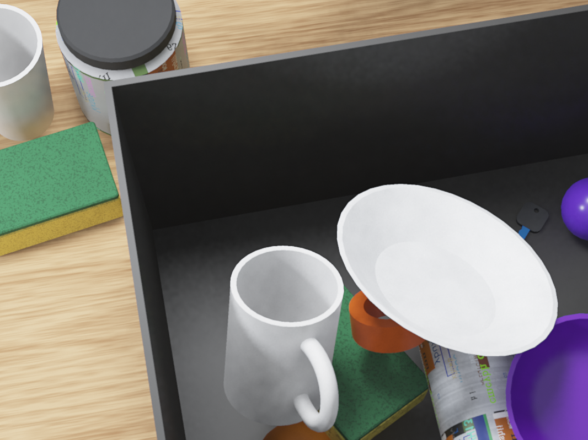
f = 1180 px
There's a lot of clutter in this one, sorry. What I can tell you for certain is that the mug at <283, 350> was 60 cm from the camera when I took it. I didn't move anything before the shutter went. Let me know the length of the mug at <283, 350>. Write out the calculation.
Depth = 60.0 cm (given)
Endpoints: (278, 425), (291, 246)
Size in pixels = √((291 - 278)² + (425 - 246)²) = 179 px
Physical size = depth · size in pixels / focal length = 60.0 · 179 / 1180 = 9.1 cm
